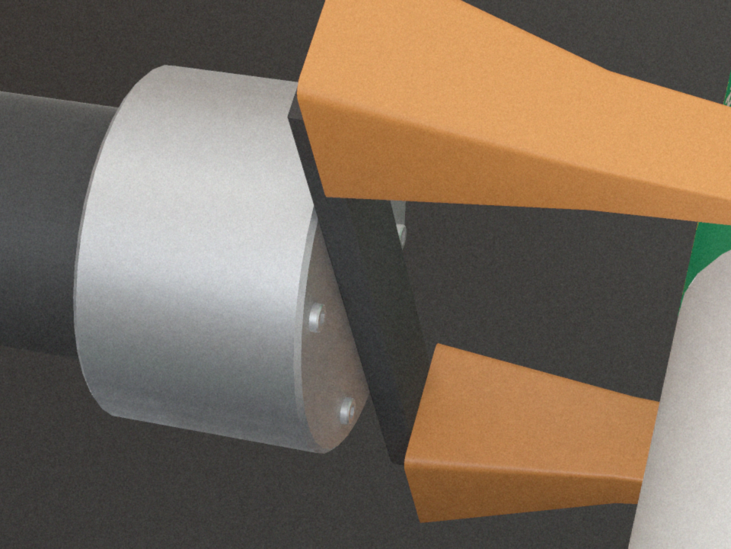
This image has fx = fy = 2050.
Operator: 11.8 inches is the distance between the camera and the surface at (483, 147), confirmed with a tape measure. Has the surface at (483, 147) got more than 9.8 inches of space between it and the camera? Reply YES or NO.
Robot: YES.
